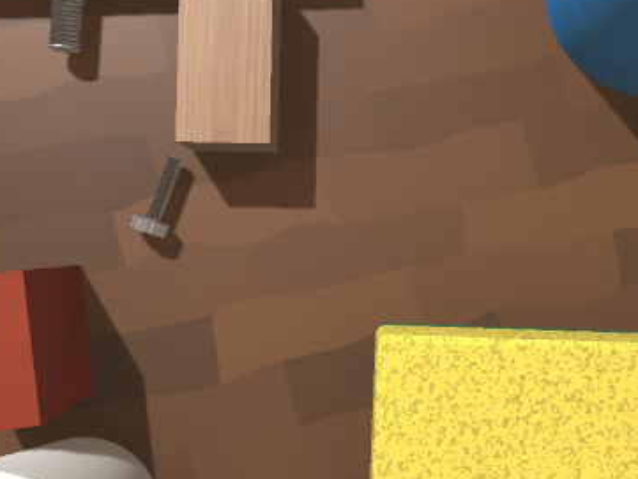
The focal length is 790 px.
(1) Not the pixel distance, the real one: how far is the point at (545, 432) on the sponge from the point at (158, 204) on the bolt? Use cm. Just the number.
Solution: 14.3
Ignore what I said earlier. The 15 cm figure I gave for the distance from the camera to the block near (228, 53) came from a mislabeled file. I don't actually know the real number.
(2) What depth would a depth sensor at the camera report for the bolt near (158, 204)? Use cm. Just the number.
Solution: 26.7
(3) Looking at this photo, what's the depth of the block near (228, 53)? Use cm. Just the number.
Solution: 24.8
